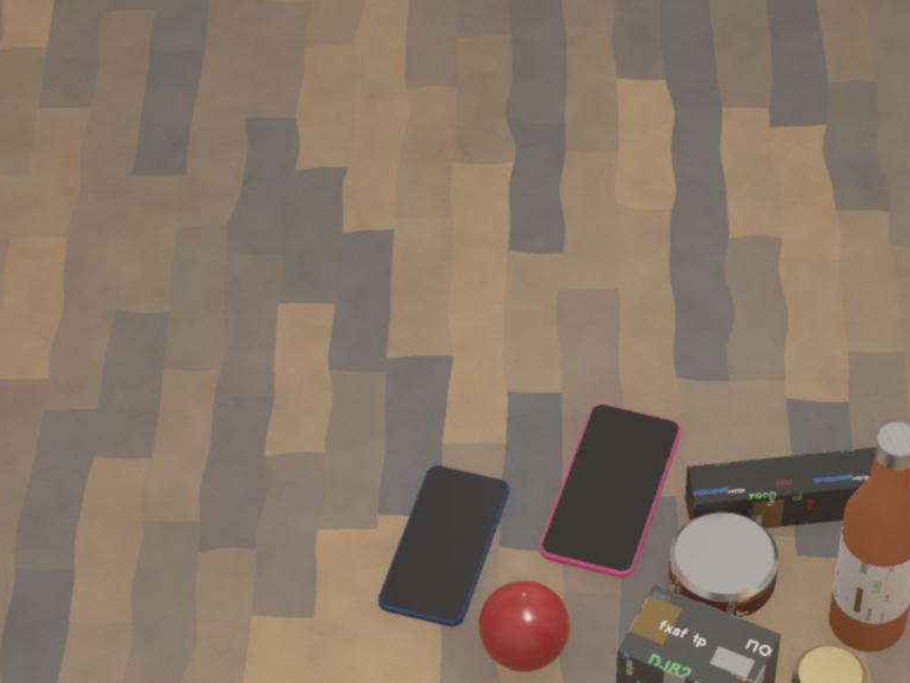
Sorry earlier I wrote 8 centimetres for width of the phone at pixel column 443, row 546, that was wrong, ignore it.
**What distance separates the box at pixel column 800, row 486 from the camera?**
204 centimetres

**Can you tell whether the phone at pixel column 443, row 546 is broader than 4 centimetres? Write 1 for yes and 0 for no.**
1

